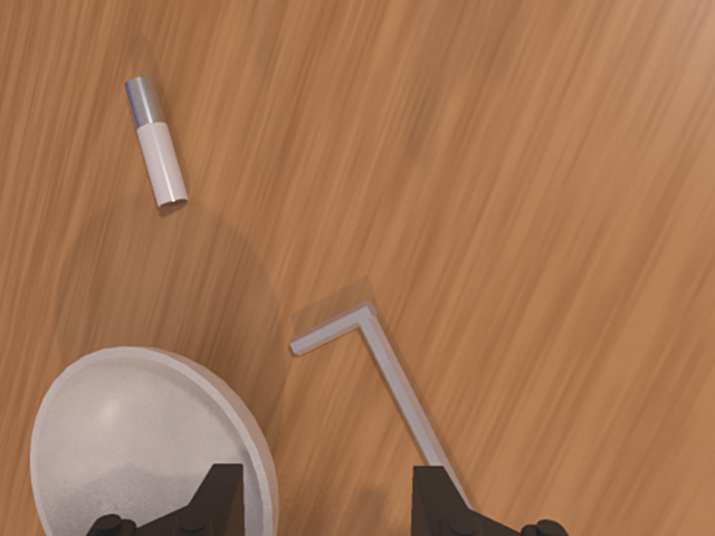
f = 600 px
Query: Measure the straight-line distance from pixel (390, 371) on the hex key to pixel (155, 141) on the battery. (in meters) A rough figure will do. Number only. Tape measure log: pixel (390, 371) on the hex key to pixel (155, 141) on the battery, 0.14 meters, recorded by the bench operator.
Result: 0.14
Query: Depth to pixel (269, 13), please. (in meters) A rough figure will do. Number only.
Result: 0.25
